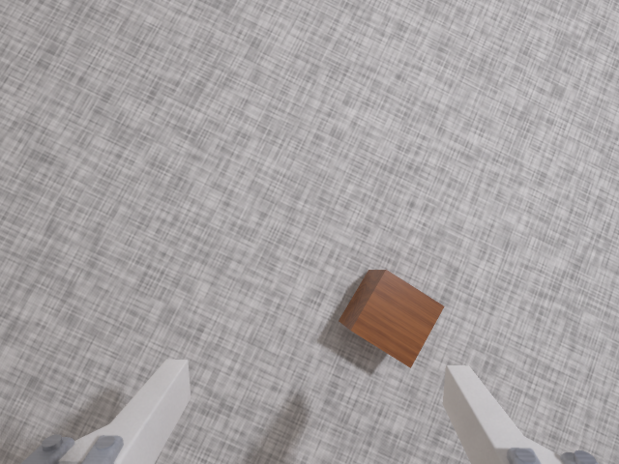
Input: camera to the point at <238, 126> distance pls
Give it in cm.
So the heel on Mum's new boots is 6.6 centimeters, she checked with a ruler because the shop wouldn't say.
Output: That's 28 centimeters.
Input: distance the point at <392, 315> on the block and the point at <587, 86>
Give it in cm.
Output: Somewhere around 27.1 centimeters.
